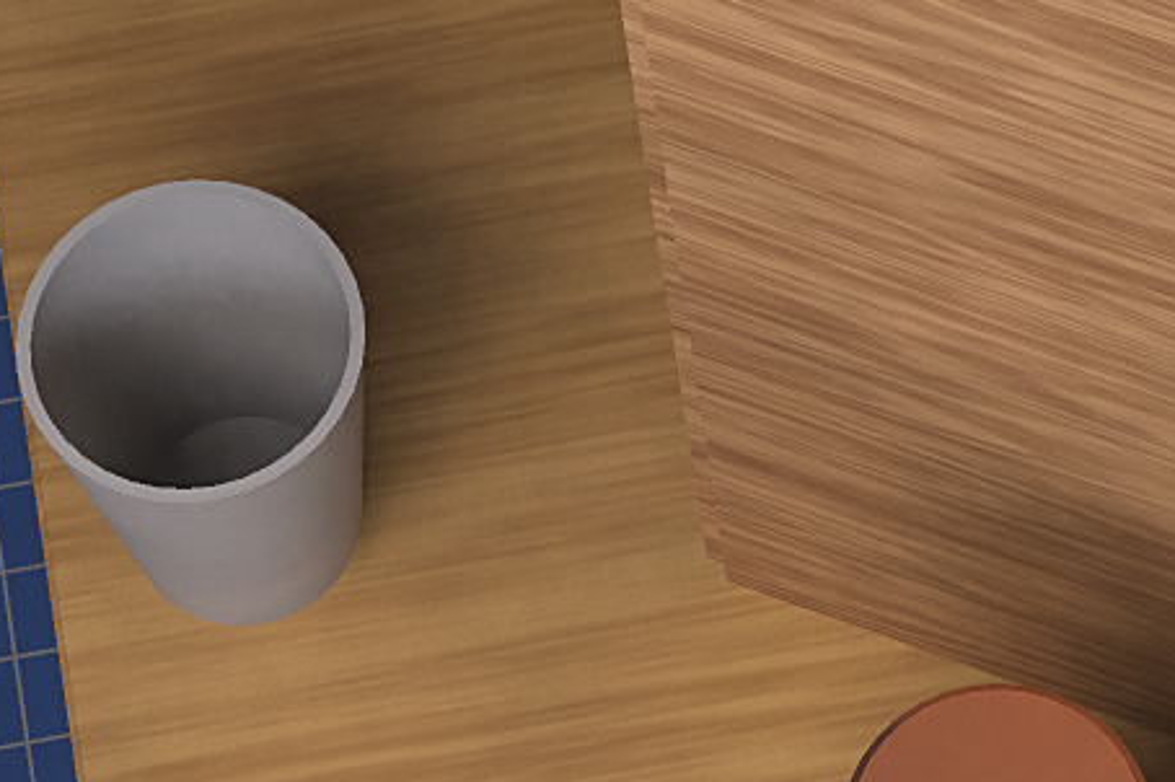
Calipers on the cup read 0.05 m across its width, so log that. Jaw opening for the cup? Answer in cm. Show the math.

Actual span = 5.0 cm (as stated)
No estimate is needed, so the answer is 5.0 cm.
